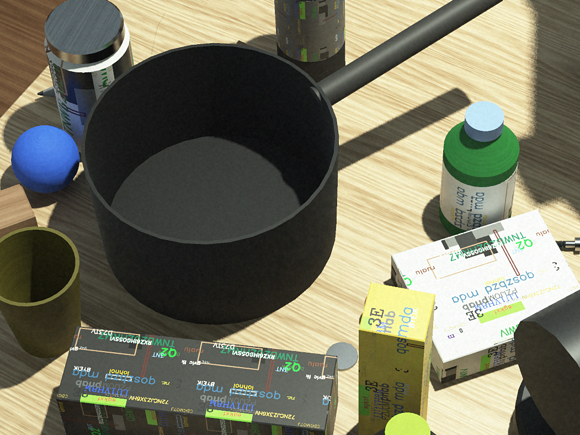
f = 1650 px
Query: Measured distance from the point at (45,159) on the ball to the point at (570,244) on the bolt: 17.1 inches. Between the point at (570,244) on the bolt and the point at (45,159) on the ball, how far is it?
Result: 17.1 inches.
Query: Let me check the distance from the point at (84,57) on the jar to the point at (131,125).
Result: 3.1 inches.
